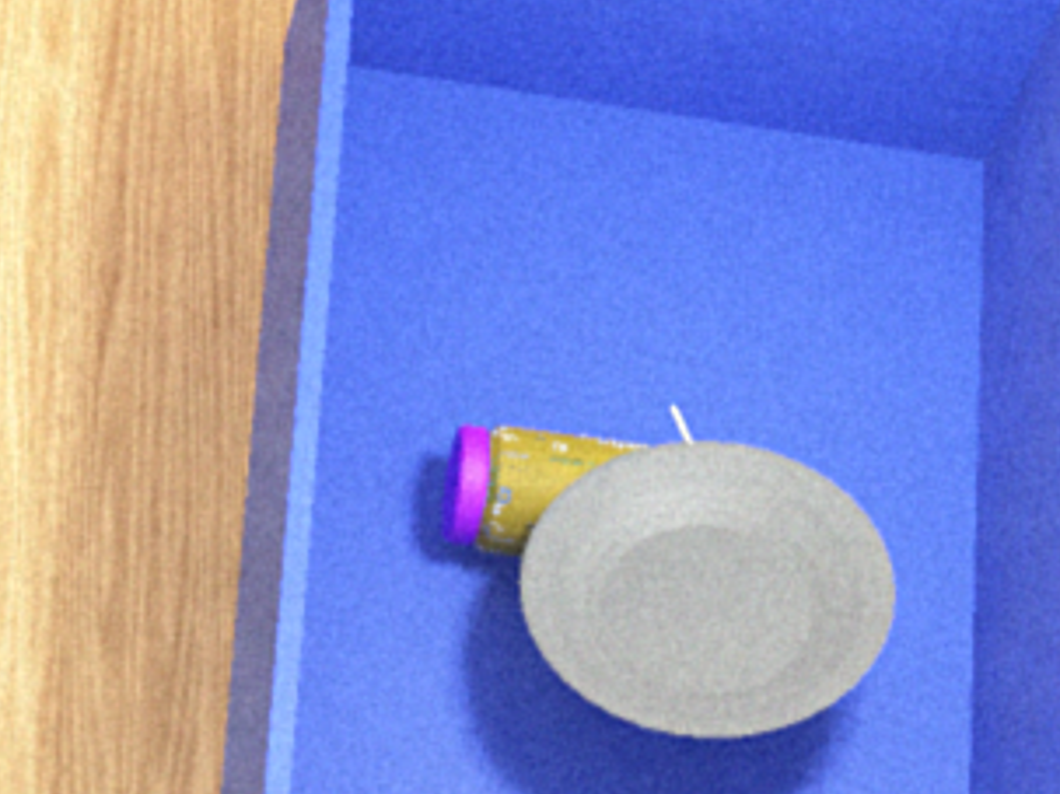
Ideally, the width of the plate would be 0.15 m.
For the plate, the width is 0.19 m.
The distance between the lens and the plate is 3.01 m.
